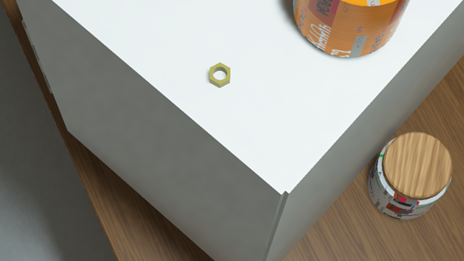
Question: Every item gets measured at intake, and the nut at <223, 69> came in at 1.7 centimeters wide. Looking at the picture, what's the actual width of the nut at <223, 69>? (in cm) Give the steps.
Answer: Real span ≈ 1.7 cm (as stated)
No estimate is needed, so the answer is 1.7 cm.
